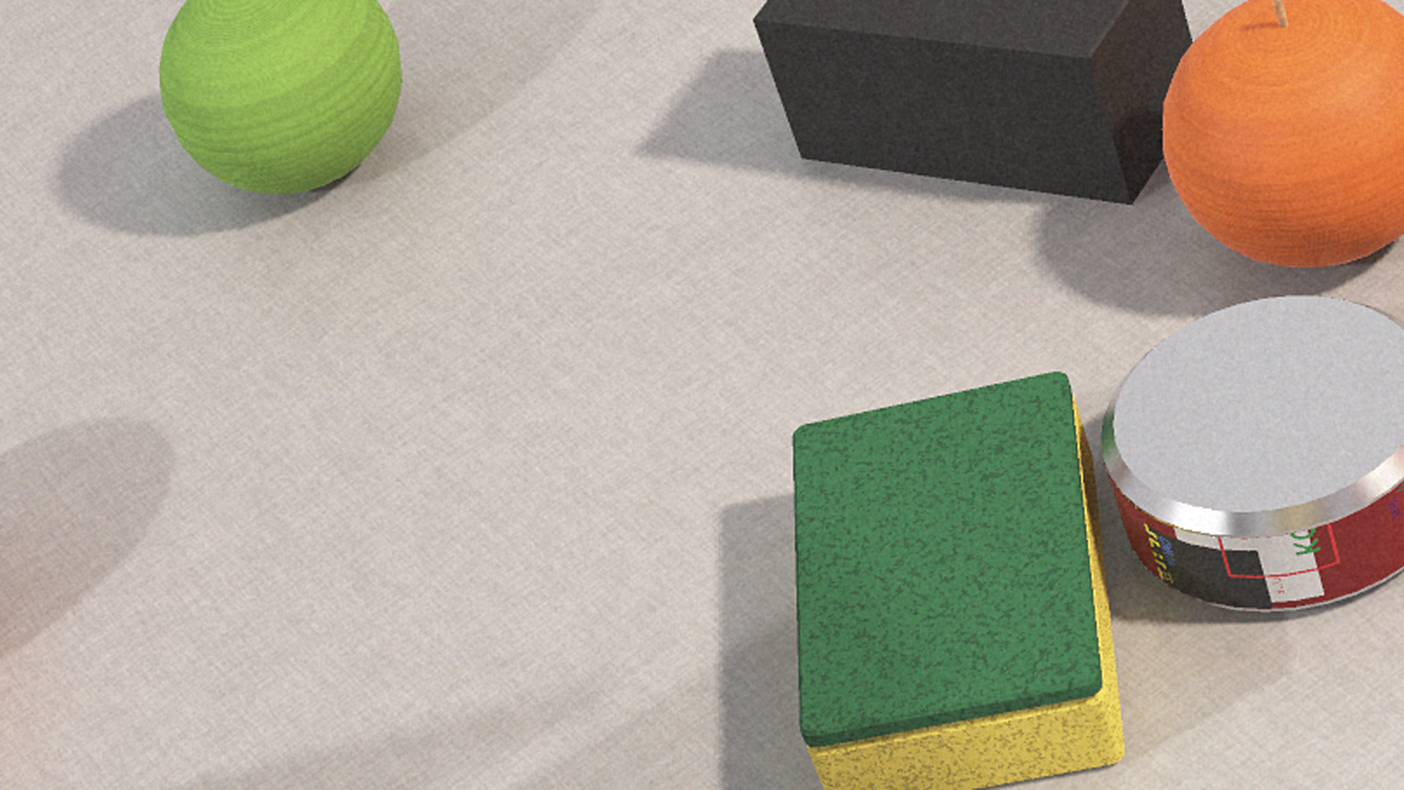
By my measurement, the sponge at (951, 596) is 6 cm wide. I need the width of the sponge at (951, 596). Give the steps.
Actual size ≈ 6.0 cm (from the question)
Answer: 6.0 cm
